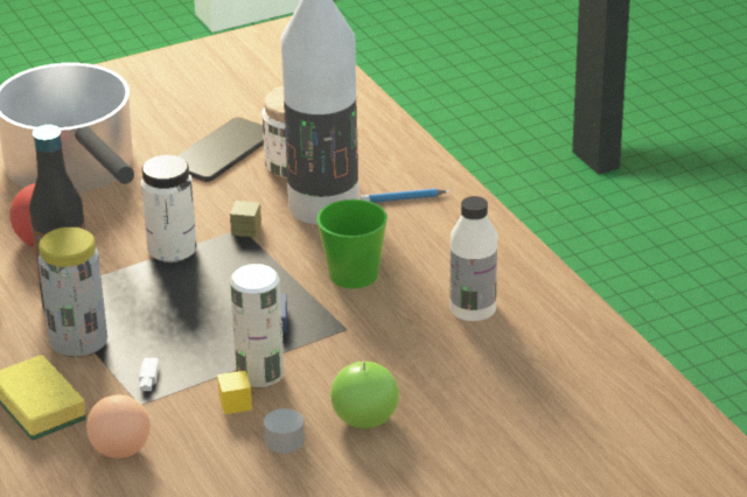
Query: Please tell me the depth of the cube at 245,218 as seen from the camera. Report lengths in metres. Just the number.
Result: 2.6
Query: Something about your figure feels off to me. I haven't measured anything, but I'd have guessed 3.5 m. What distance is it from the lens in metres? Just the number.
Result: 2.6
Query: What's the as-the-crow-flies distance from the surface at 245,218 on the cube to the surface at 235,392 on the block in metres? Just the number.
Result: 0.3
